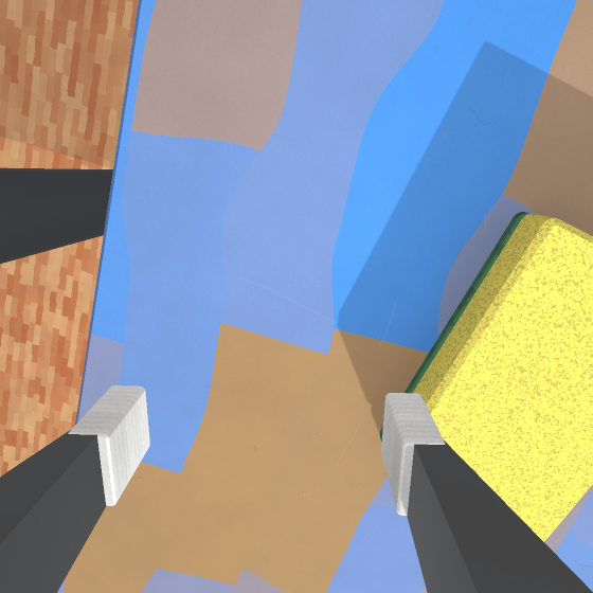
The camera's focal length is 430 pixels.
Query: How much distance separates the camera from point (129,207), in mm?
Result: ~162 mm.
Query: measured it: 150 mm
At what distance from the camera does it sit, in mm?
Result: 150 mm.
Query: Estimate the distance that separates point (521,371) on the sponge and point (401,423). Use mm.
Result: ~64 mm.
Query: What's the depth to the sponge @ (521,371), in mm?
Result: ~132 mm.
